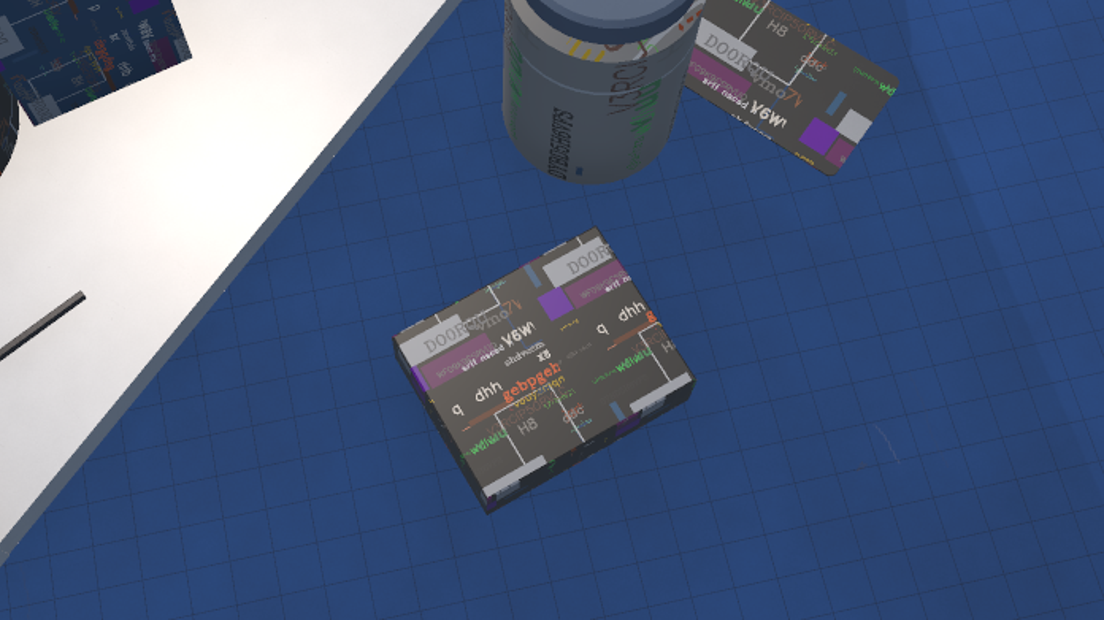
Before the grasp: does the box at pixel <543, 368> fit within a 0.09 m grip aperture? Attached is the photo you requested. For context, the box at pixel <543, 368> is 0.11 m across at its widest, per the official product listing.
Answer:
nope
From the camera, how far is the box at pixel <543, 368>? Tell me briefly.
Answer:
Depth: 0.69 m.
